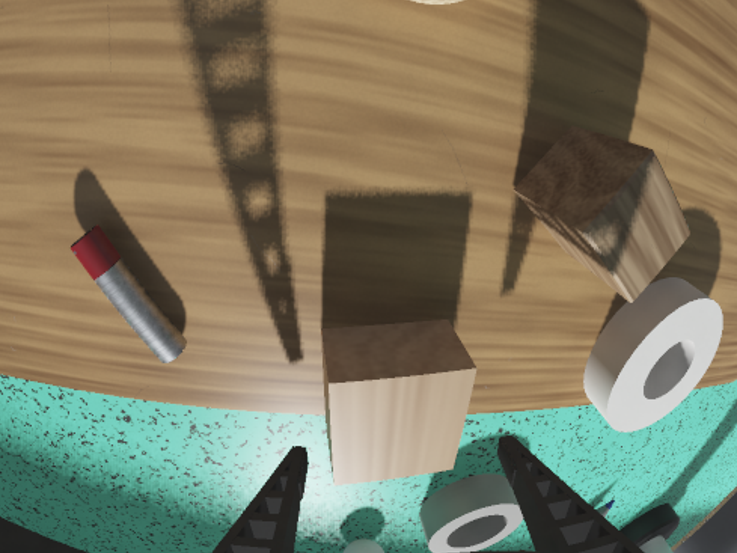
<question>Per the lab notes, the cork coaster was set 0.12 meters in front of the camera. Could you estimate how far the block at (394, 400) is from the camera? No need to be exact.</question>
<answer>The range from the camera to the block at (394, 400) is 0.11 meters.</answer>
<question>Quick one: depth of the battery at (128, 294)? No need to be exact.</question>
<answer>The camera sees the battery at (128, 294) at a depth of 0.1 meters.</answer>
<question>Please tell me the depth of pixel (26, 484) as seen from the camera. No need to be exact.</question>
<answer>The camera sees pixel (26, 484) at a depth of 0.15 meters.</answer>
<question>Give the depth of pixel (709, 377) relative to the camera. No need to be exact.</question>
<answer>Pixel (709, 377) has a depth from the camera of 0.19 meters.</answer>
